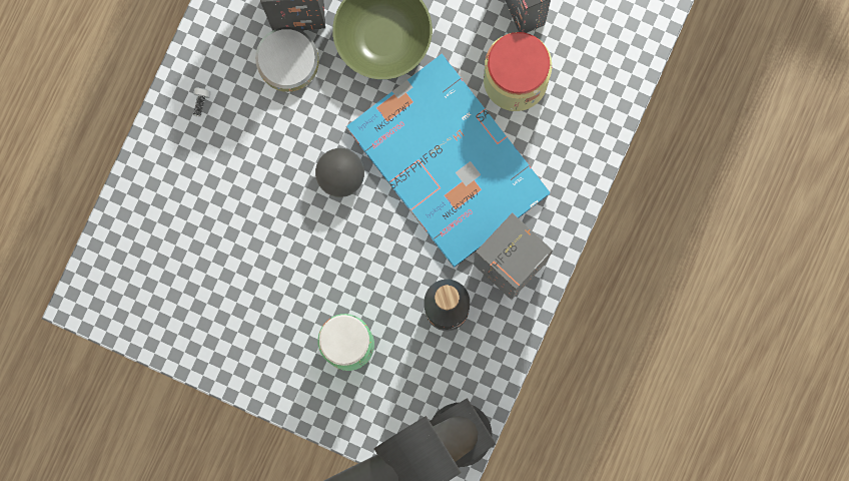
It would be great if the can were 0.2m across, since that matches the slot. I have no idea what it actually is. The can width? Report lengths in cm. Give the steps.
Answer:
Distance from the camera ≈ 289.4 cm
Opposite edges: (259, 73), (315, 45)
Apparent span = √((315 - 259)² + (73 - 45)²) = 63 px
Focal length ≈ 2130 px
Physical span = distance from the camera · apparent span / focal length = 289.4 · 63 / 2130 = 8.6 cm
